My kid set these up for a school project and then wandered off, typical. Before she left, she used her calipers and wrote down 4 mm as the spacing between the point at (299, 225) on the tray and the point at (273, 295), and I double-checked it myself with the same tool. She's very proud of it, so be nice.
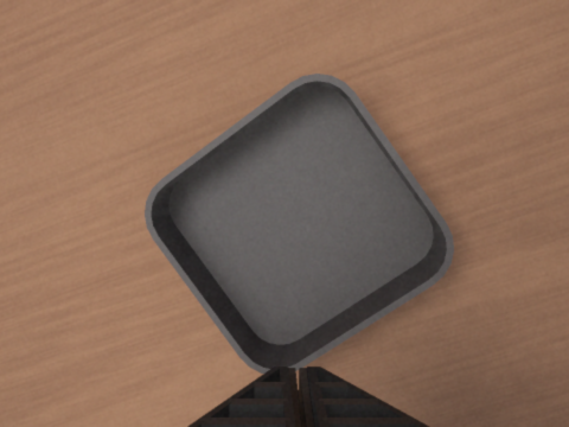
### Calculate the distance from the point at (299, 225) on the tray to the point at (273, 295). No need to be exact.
That 4 mm doesn't fit this picture. I'd estimate 4 centimetres.

